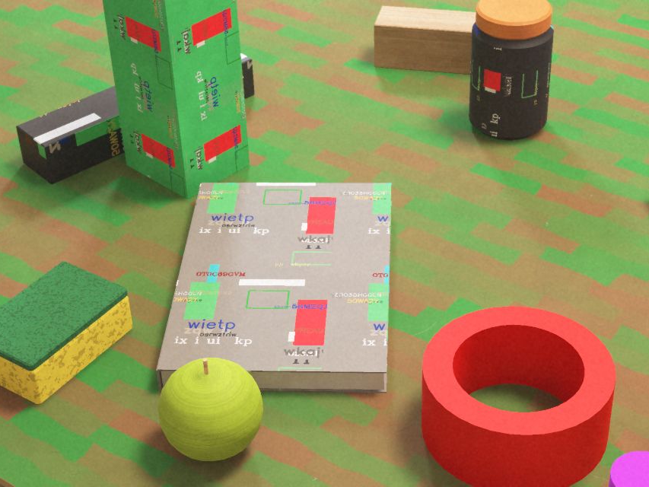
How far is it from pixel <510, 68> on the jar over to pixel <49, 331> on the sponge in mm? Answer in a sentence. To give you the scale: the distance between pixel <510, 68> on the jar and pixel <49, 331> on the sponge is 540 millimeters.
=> The straight-line distance between pixel <510, 68> on the jar and pixel <49, 331> on the sponge is 540 millimeters.
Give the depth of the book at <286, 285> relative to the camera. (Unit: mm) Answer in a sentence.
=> The depth at the book at <286, 285> is 1154 millimeters.
